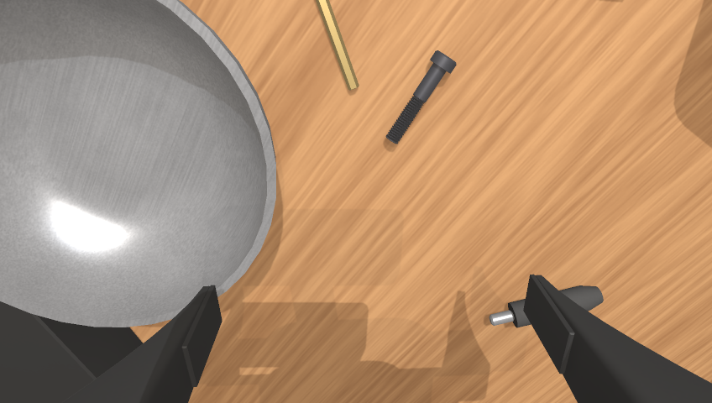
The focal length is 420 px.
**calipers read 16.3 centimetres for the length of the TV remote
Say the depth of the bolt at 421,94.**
15.8 centimetres

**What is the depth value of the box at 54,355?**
16.9 centimetres

